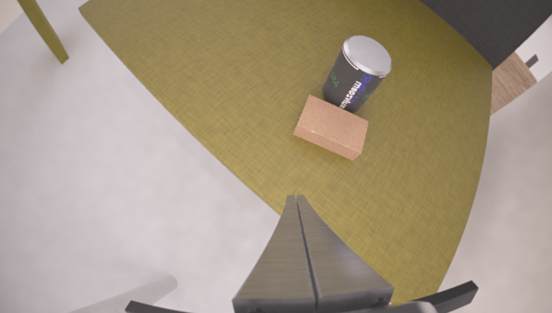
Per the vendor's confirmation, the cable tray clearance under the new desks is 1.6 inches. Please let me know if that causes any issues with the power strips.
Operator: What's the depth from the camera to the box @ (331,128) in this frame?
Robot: Approximately 12.6 inches.
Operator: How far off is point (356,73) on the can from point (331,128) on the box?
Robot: Somewhere around 3.3 inches.
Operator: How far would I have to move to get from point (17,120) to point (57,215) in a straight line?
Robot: Just about 42.7 inches.
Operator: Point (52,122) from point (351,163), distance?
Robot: Somewhere around 78.4 inches.
